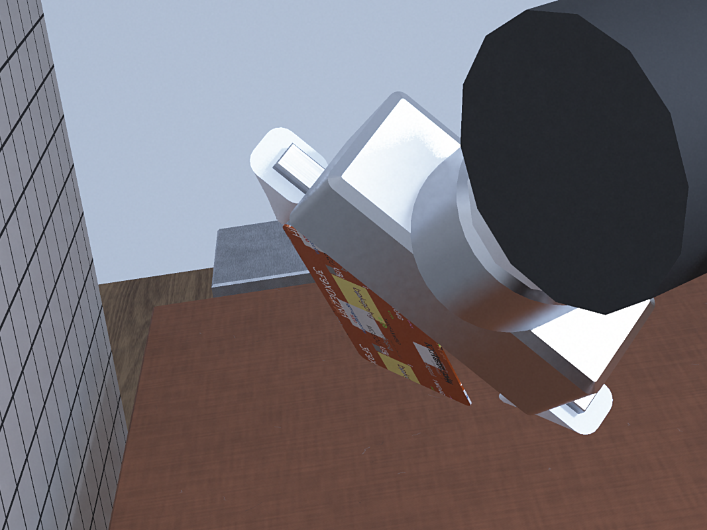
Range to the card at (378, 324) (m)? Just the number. 0.601
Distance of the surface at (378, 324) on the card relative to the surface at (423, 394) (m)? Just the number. 0.628
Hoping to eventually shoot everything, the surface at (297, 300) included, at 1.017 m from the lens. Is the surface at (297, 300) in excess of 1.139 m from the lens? Yes
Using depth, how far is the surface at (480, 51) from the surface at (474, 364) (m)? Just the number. 0.174
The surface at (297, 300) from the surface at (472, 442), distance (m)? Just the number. 0.362
